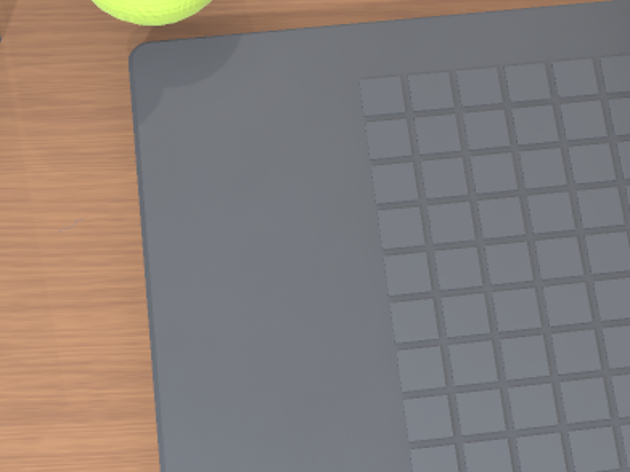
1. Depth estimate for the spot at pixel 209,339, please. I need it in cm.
73.9 cm.
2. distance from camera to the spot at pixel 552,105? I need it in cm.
77.9 cm.
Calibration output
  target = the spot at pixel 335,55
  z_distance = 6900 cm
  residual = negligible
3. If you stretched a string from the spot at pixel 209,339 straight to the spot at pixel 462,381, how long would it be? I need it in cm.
9.2 cm.
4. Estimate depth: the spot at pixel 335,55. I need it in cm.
That 6900 cm doesn't fit this picture. I'd estimate 79 cm.
